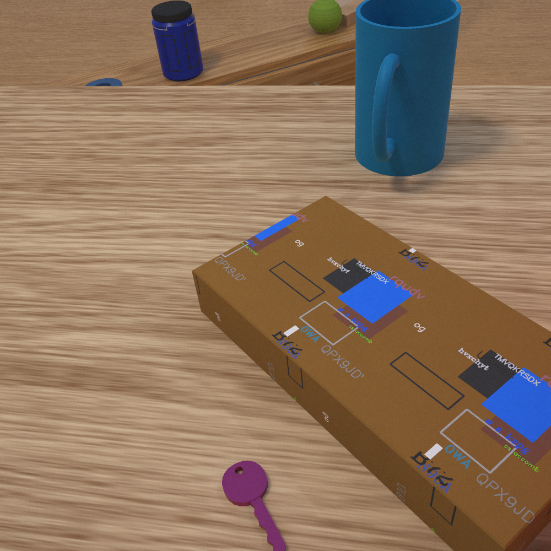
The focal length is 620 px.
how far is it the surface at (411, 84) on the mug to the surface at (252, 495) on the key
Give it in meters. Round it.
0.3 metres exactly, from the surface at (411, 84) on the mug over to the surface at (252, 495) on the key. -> 0.3 metres
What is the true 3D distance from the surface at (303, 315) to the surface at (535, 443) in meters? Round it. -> 0.13 metres
